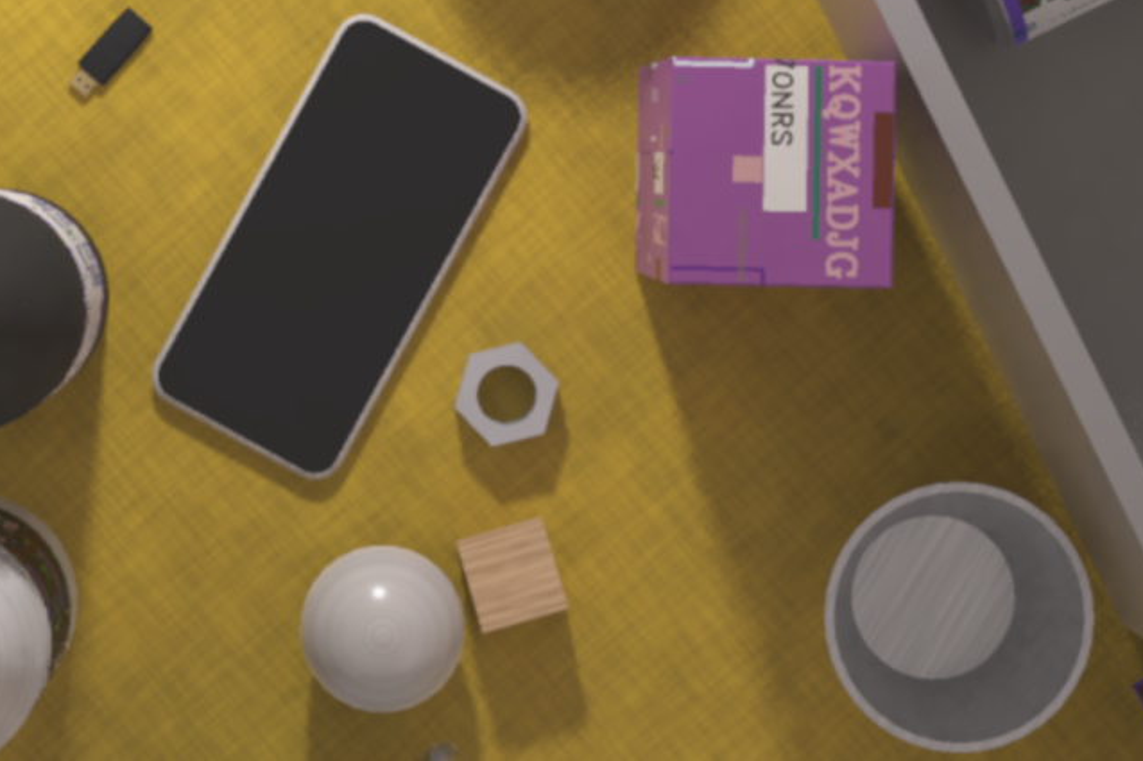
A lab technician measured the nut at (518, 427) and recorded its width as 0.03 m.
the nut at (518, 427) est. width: 0.03 m
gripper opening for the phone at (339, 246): 0.06 m
